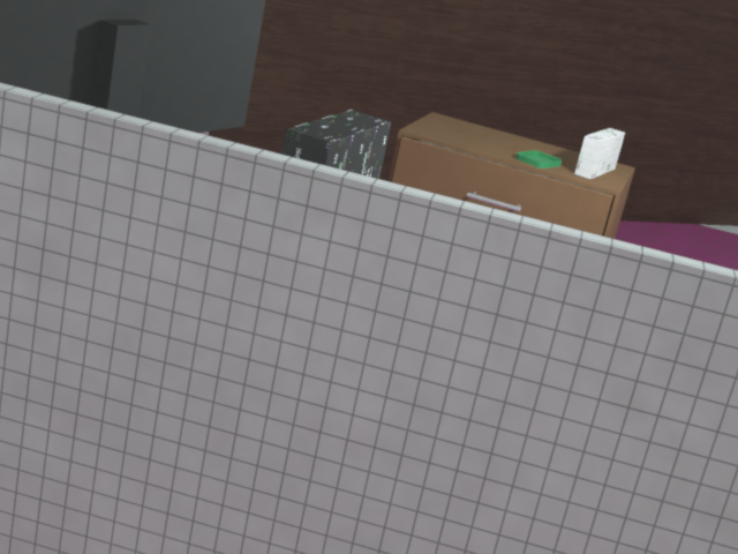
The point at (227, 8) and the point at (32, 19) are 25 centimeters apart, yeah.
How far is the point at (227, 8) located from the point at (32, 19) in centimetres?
25
